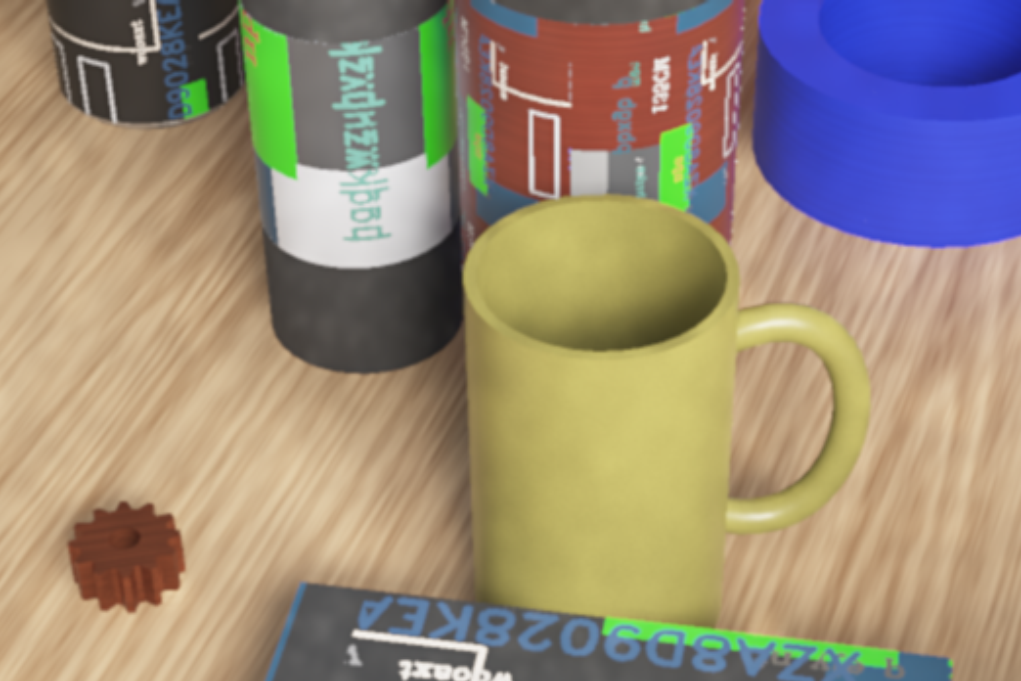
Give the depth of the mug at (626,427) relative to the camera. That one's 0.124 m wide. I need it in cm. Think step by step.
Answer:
Physical size ≈ 12.4 cm (your figure)
Edge pixels: (468, 411), (869, 411)
Size in the image = 869 − 468 = 401 px
Focal length ≈ 2480 px
Depth = focal length × physical size ÷ size in the image = 2480 × 12.4 ÷ 401 = 76.7 cm
